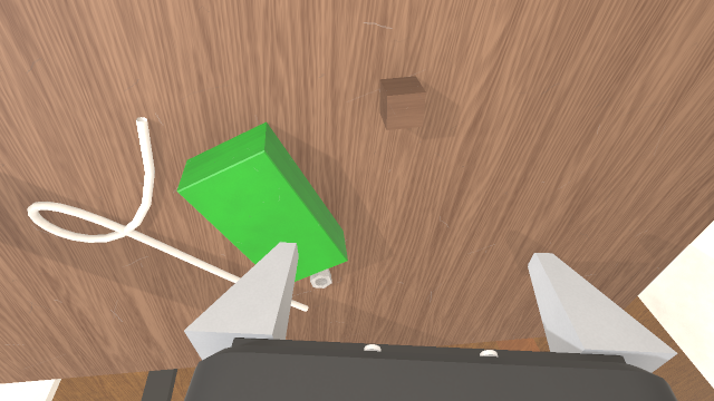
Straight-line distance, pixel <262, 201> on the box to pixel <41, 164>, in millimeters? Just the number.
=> 152
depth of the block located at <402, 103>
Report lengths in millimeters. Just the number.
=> 236
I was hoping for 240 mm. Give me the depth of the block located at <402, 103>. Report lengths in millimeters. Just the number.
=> 236
